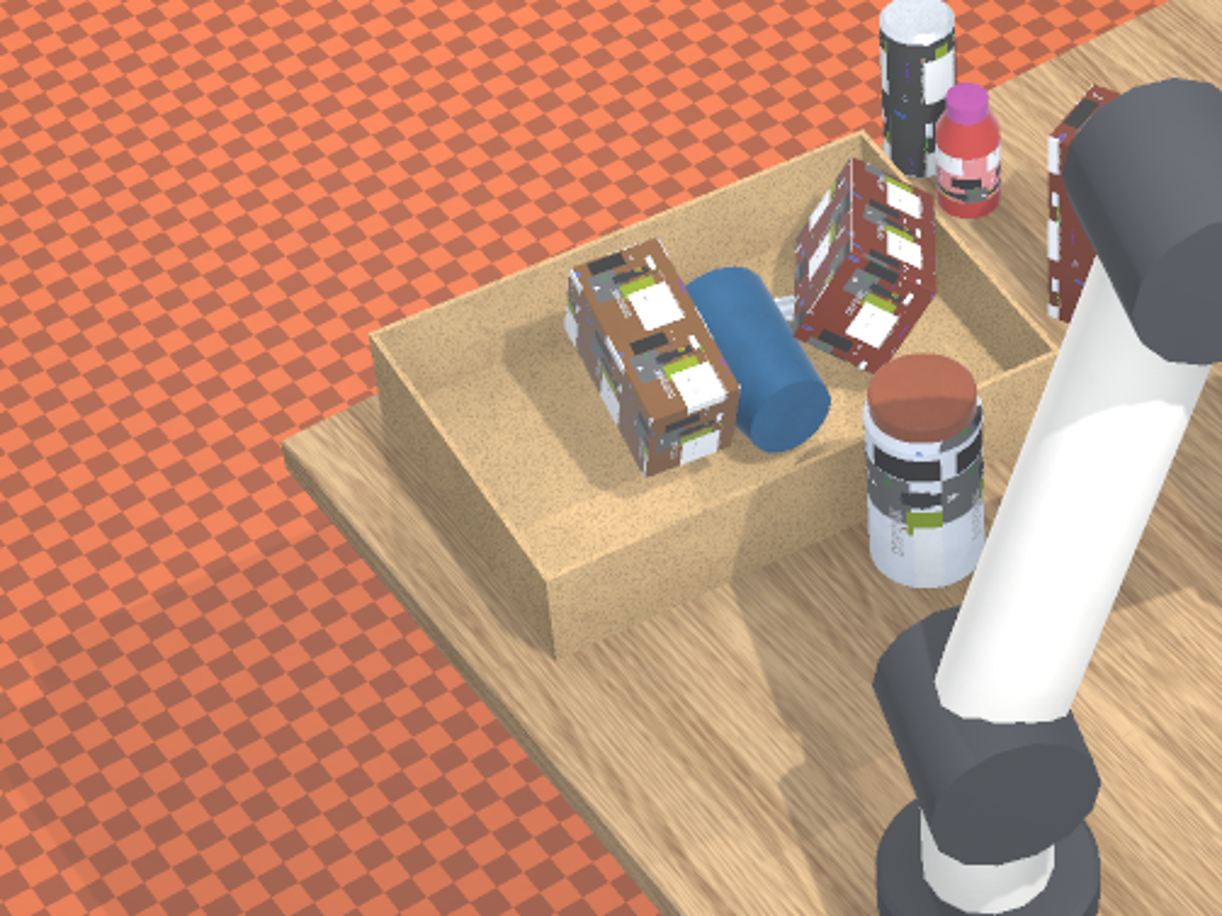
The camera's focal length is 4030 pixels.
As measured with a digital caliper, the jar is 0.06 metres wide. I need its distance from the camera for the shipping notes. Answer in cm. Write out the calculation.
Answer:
Real size = 6.0 cm (from the question)
Edges: (868, 472), (982, 467)
Size in pixels = √((982 - 868)² + (472 - 467)²) = 114 px
Depth = focal length · real size / size in pixels = 4030 · 6.0 / 114 = 212.1 cm
